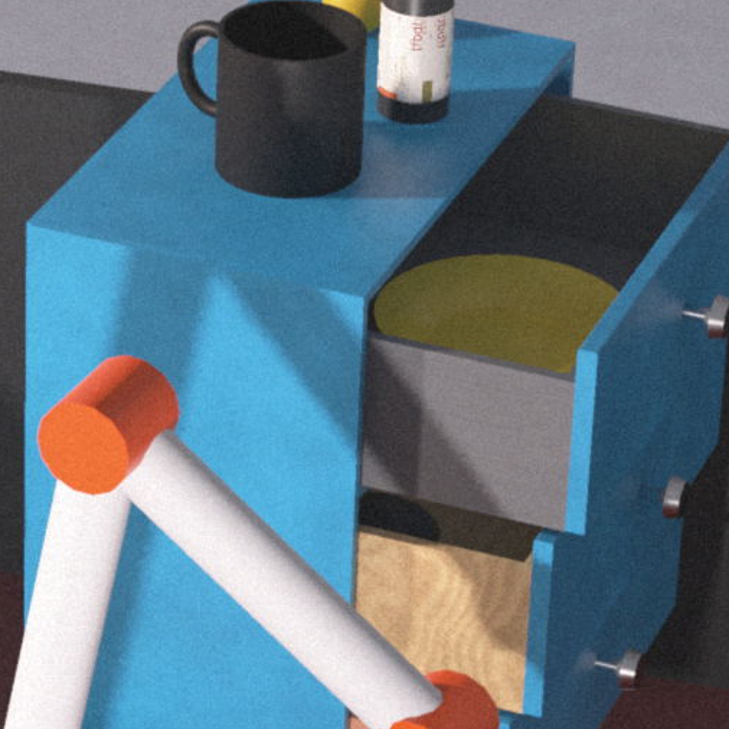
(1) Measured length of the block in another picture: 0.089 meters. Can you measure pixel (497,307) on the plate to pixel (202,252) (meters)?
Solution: Approx. 0.28 meters.
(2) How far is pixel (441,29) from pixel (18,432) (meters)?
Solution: Approx. 0.63 meters.
